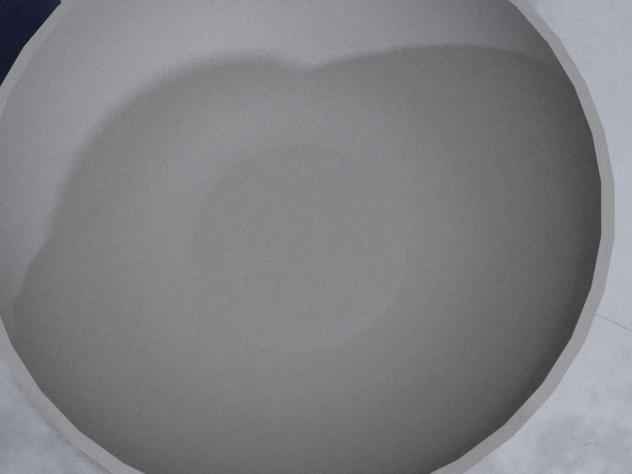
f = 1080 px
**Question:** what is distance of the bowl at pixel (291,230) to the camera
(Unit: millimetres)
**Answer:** 292 millimetres.

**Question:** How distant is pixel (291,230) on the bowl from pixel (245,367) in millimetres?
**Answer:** 39 millimetres.

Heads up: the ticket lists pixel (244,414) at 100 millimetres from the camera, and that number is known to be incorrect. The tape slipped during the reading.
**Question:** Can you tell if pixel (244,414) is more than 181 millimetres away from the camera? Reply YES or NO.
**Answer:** YES.

